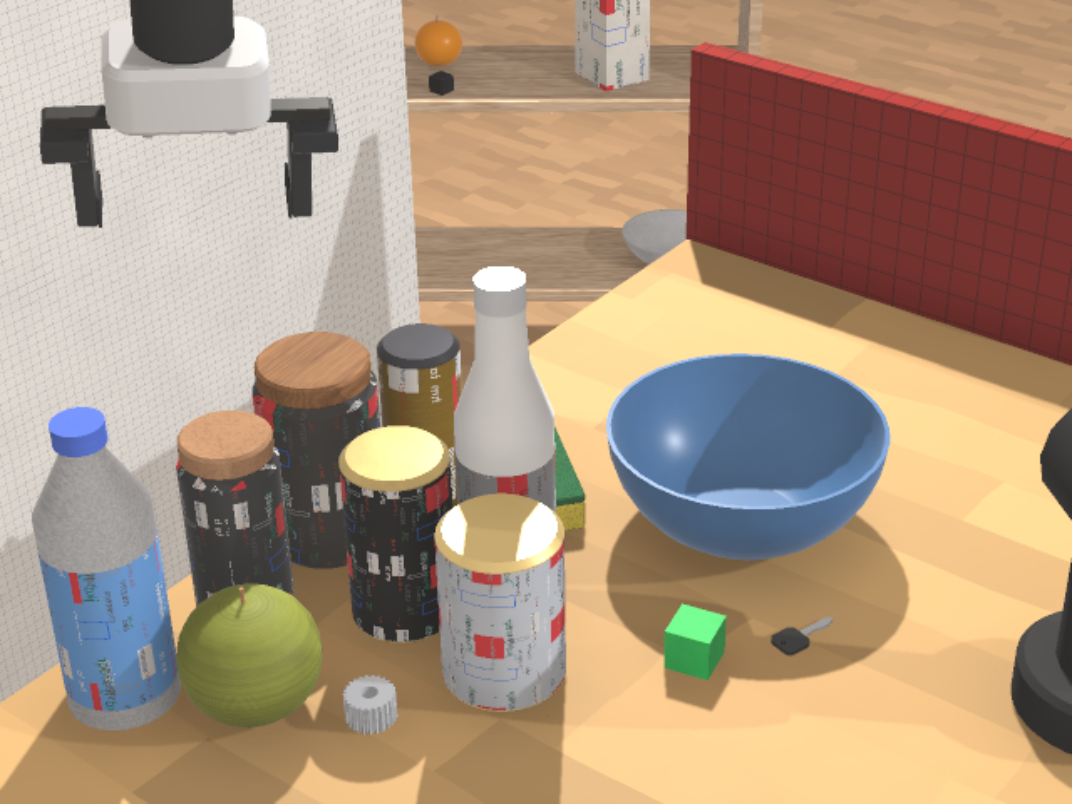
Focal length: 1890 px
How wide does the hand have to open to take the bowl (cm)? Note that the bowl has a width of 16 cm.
16 cm
